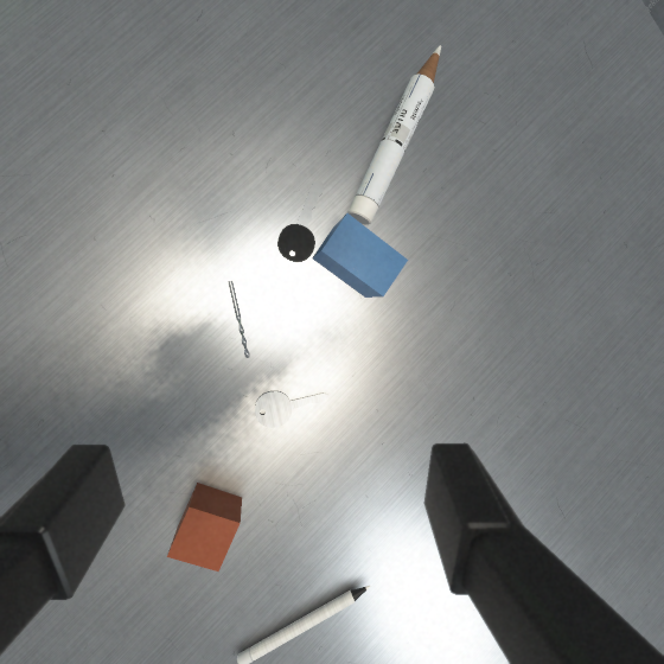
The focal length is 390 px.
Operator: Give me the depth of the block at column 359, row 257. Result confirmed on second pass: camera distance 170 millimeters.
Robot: 170 millimeters
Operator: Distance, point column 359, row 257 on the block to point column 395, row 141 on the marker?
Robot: approximately 64 millimeters
